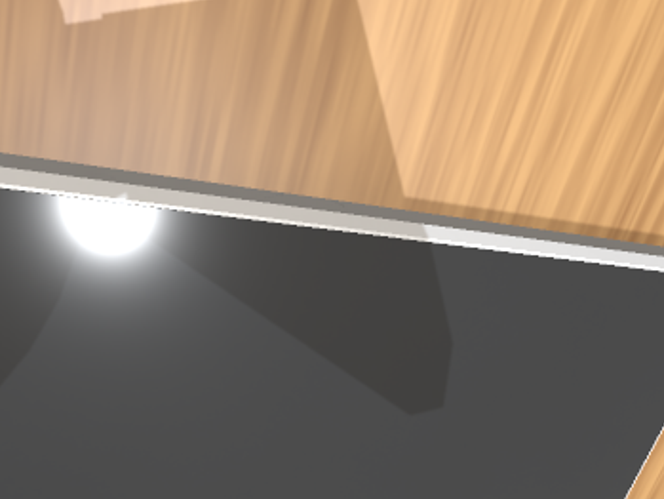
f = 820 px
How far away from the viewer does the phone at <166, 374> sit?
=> The phone at <166, 374> sits about 11.4 cm away.
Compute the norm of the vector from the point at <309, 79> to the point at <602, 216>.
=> Somewhere around 5.7 cm.
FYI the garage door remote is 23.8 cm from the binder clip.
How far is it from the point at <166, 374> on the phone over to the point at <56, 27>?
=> Just about 4.7 cm.
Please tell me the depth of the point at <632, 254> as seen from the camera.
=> 13.4 cm, roughly.
